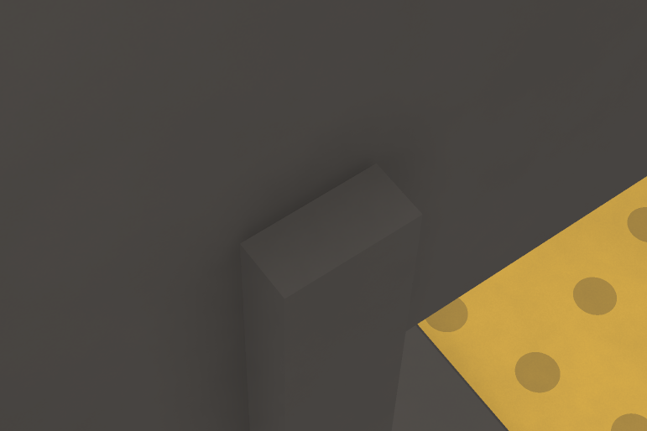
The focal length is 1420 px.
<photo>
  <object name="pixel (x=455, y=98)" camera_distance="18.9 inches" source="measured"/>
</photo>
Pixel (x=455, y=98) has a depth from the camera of 18.9 inches.
